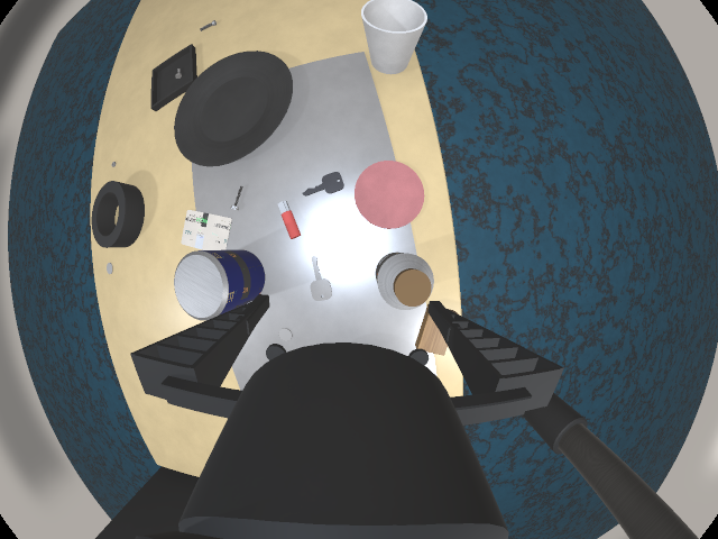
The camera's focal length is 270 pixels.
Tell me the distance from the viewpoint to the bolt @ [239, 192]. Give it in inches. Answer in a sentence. The scene depth at the bolt @ [239, 192] is 13 inches.
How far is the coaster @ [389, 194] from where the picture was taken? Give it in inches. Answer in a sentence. The camera sees the coaster @ [389, 194] at a depth of 13 inches.
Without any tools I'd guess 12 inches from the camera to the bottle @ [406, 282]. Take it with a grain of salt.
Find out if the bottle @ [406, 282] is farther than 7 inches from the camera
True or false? True
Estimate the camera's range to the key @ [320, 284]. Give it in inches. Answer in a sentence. The depth of the key @ [320, 284] is 14 inches.
